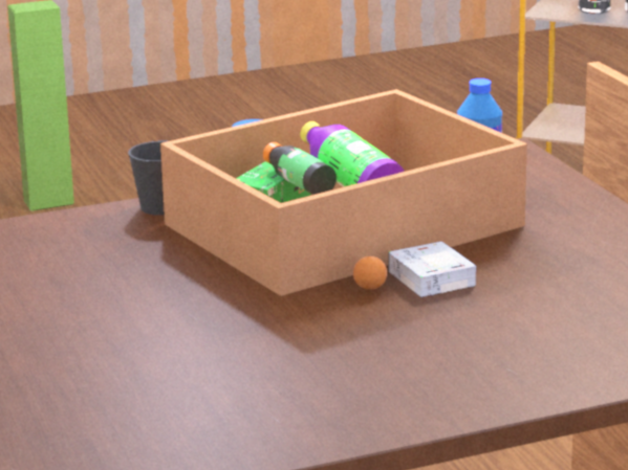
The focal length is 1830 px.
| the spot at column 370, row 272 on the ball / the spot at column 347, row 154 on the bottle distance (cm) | 19 |
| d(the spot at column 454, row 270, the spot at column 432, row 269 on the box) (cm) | 3 |
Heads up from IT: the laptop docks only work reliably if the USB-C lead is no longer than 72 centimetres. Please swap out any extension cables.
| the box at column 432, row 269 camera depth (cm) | 232 |
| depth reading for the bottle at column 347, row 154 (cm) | 242 |
